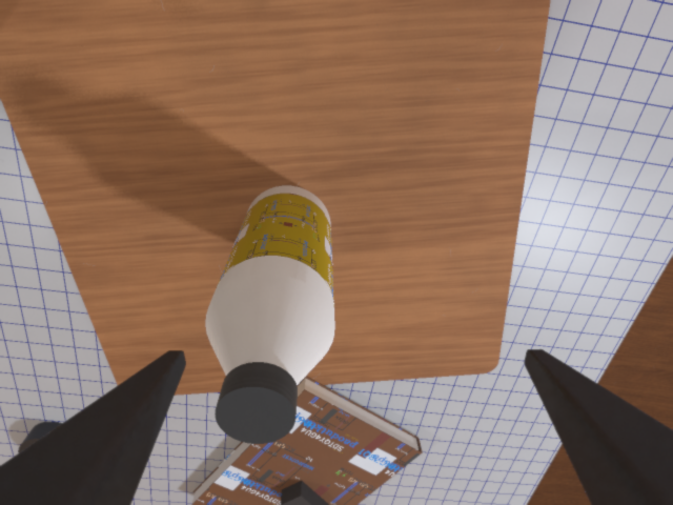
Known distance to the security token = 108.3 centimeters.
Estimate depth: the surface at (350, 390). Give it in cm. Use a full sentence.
The range from the camera to the surface at (350, 390) is 39.3 centimeters.
